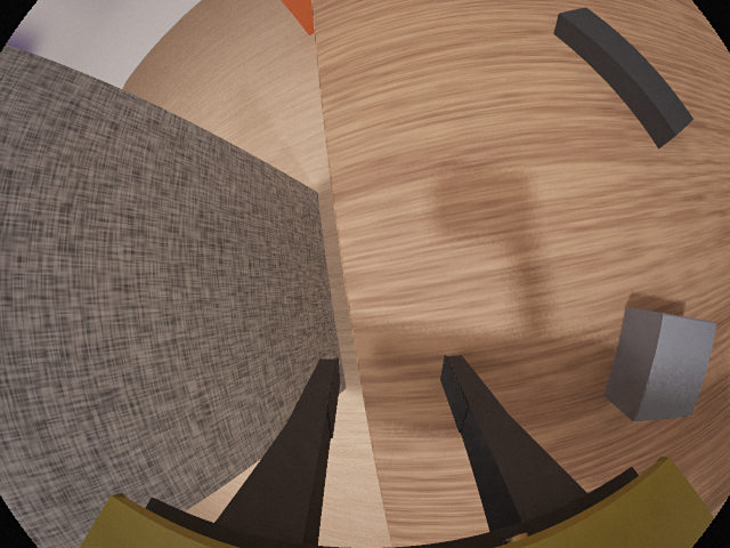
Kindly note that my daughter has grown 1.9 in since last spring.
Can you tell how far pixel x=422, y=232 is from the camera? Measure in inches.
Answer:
4.7 in.
